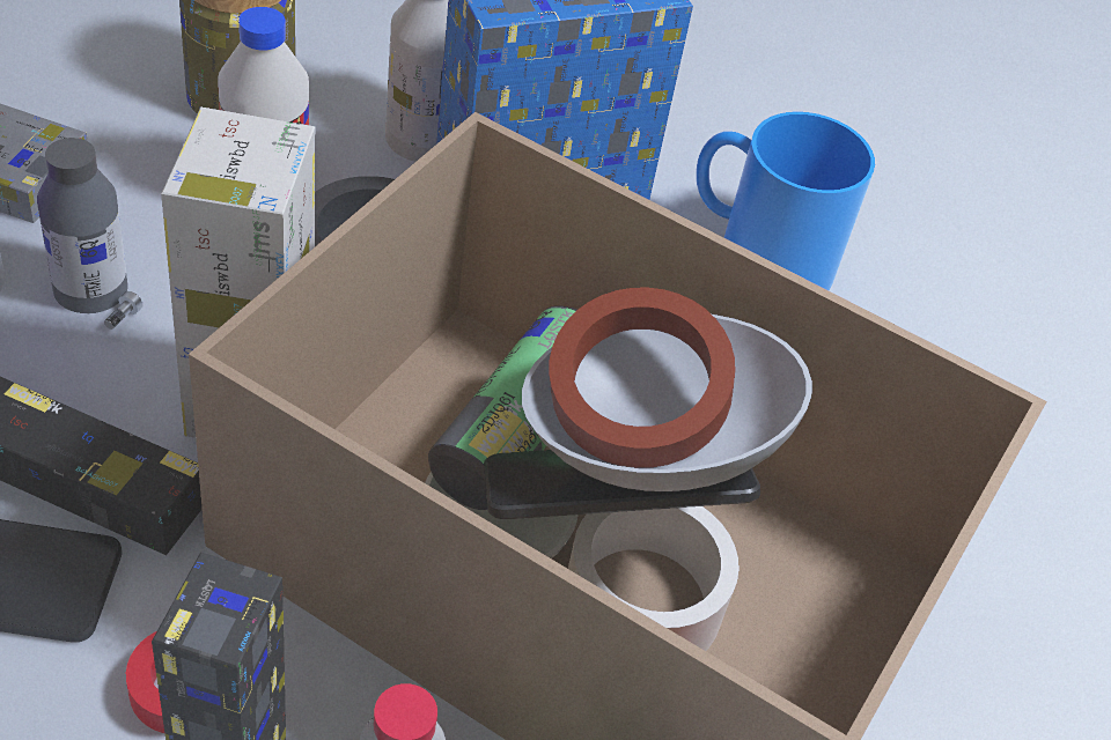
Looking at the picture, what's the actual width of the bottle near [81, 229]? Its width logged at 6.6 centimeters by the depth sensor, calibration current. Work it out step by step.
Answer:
Real size ≈ 6.6 cm (as stated)
There's nothing to calculate: the width is 6.6 cm.
